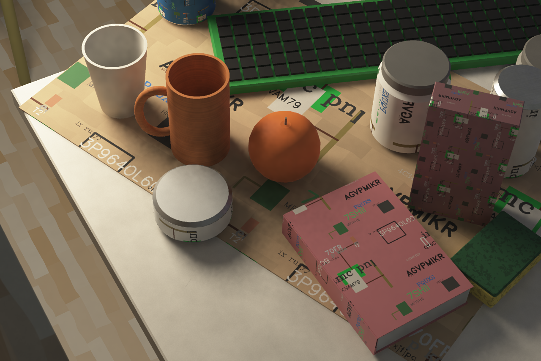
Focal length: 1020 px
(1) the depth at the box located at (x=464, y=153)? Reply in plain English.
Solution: The depth is 1.03m.
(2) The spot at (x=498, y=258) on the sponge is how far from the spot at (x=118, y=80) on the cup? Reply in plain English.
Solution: 0.45m or so.
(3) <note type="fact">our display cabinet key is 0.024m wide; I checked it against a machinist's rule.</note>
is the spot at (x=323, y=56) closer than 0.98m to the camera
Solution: No.
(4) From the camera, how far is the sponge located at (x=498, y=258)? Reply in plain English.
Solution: Around 1.05m.
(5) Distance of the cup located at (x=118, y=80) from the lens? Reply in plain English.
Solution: It's about 1.13m away.
